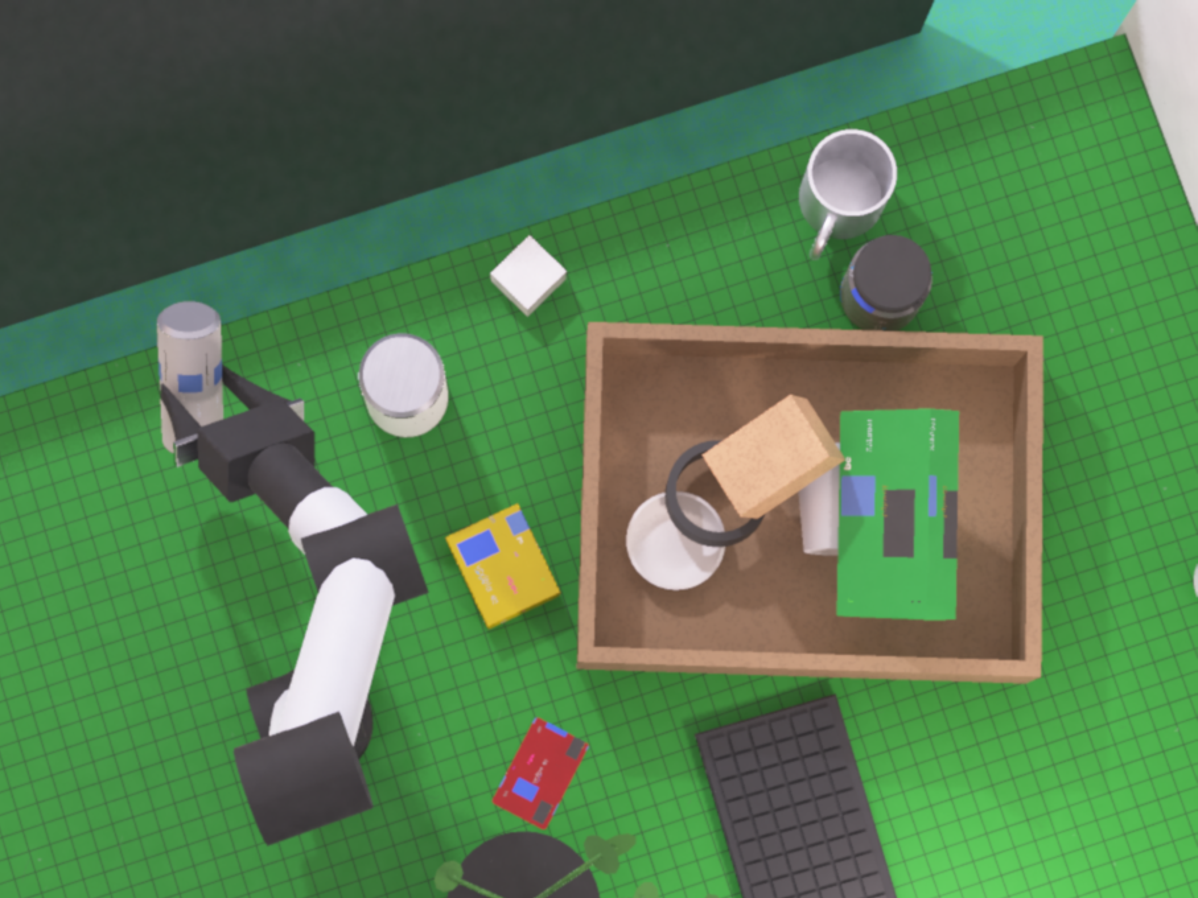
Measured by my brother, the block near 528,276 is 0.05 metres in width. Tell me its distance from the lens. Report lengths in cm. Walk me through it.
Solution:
Actual span = 5.0 cm, as given
Edges: (507, 296), (548, 255)
Span in the image = sqrt((548 - 507)**2 + (296 - 255)**2) = 58 px
Focal length ~ 2740 px
Distance = focal length * actual span / span in the image = 2740 * 5.0 / 58 = 236.2 cm
